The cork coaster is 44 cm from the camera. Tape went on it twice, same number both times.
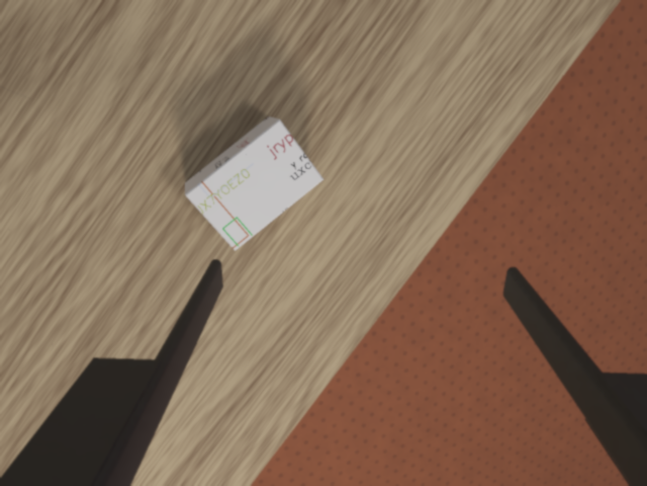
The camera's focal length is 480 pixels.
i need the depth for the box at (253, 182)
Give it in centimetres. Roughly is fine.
28 cm

